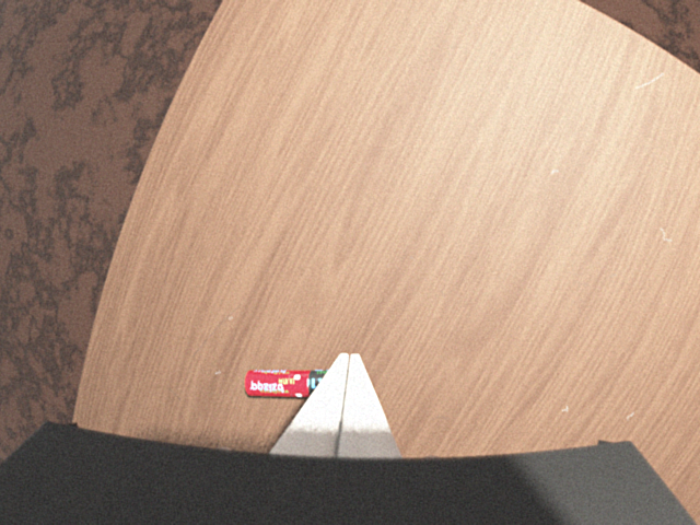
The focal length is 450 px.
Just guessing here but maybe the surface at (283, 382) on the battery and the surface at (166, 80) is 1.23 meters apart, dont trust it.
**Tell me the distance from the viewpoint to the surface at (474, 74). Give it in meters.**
0.2 meters.

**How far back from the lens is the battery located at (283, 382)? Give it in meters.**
0.23 meters.

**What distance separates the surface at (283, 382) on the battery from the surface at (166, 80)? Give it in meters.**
1.29 meters.

